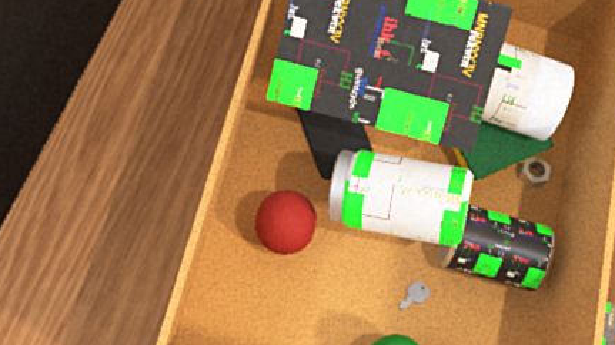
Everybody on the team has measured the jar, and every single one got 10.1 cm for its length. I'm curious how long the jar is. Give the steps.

Physical size = 10.1 cm (given)
No estimate is needed, so the answer is 10.1 cm.
